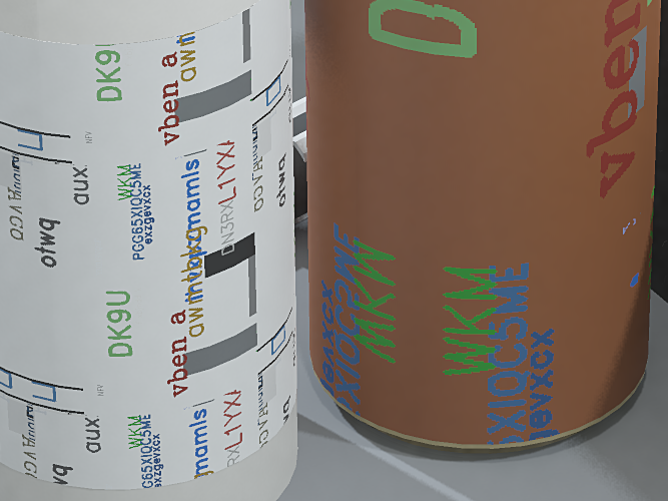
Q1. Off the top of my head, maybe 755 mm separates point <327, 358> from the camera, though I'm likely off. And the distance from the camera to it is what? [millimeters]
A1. Approximately 809 mm.

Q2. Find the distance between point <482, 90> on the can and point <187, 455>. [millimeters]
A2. About 86 mm apart.

